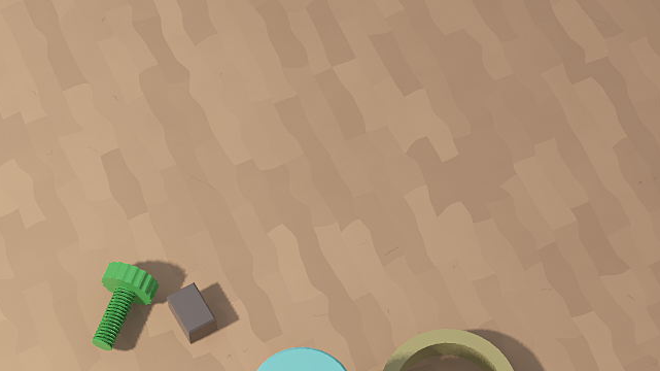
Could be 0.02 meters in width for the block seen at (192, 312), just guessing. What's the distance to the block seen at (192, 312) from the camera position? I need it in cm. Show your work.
True size: about 2.4 cm
Edges: (177, 321), (206, 304)
Size in pixels = sqrt((206 - 177)^2 + (321 - 304)^2) = 34 px
Focal length: about 1880 px
Distance = focal length * true size / size in pixels = 1880 * 2.4 / 34 = 132.7 cm
